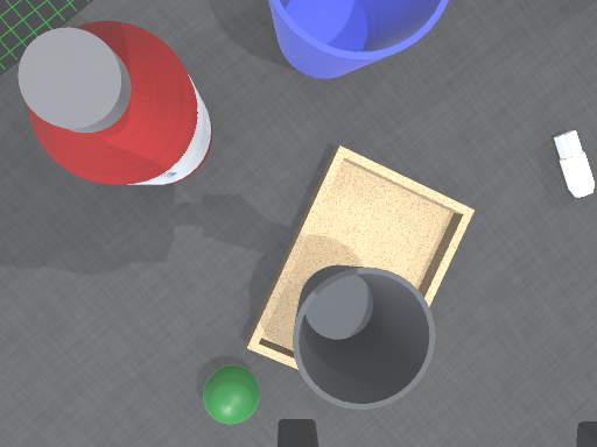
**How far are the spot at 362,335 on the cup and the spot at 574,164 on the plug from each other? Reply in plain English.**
approx 0.175 m

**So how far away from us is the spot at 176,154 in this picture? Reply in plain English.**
The depth is 0.204 m.

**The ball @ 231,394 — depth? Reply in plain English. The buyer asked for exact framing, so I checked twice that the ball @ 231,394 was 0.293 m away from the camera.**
0.293 m, going by the figure you gave.

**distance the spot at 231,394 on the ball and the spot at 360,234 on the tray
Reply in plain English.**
Straight line: 0.125 m.

